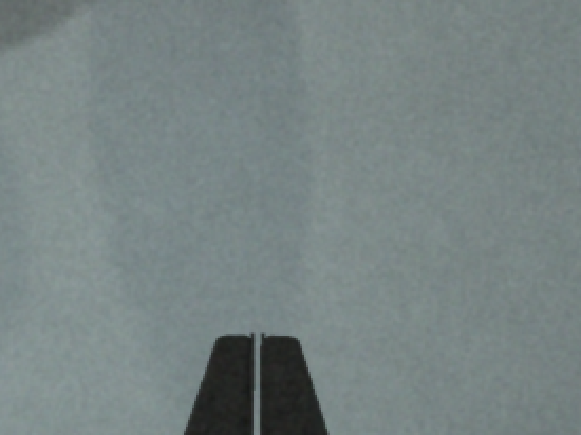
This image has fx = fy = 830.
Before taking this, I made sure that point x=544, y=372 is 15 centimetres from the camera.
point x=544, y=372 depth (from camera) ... 15 centimetres
